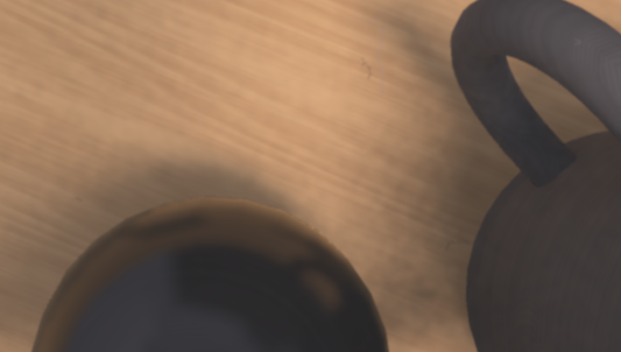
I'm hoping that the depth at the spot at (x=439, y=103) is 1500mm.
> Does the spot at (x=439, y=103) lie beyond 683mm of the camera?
No.
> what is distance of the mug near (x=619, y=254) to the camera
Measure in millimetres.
101mm.
